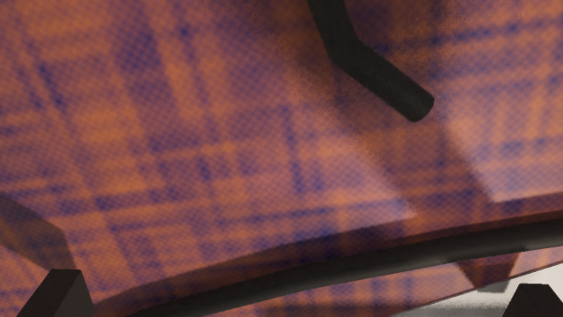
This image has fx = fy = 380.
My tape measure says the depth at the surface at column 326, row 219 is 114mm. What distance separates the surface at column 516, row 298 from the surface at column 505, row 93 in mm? 66mm
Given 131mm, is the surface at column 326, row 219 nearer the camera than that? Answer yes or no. Yes
